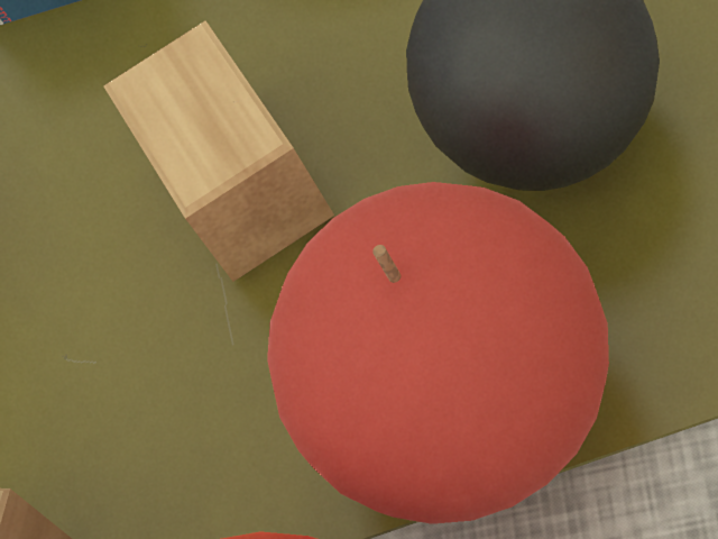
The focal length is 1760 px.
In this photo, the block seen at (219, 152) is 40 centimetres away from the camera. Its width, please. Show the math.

Distance from the camera: about 40.0 cm (as stated)
Opposite edges: (165, 185), (271, 116)
Apparent size = sqrt((271 - 165)^2 + (185 - 116)^2) = 126 px
Actual size = distance from the camera * apparent size / focal length = 40.0 * 126 / 1760 = 2.9 cm
